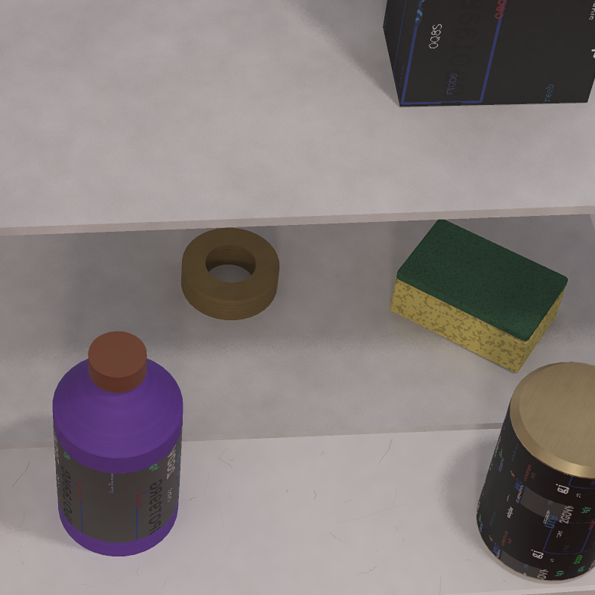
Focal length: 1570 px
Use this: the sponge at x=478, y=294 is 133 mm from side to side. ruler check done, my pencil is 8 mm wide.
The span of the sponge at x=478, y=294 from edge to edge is 133 mm.
